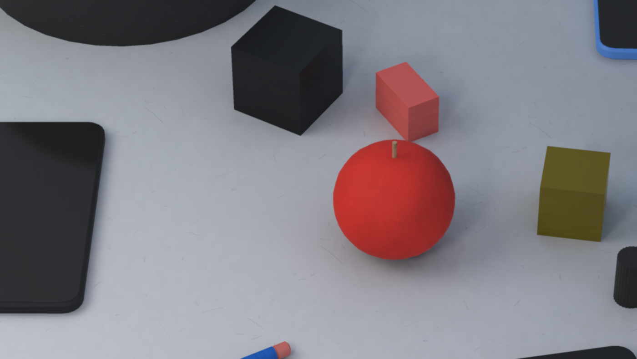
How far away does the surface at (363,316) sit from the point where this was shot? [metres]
roughly 1.23 meters
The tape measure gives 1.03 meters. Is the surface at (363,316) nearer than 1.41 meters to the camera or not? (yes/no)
yes
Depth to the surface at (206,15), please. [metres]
roughly 1.18 meters
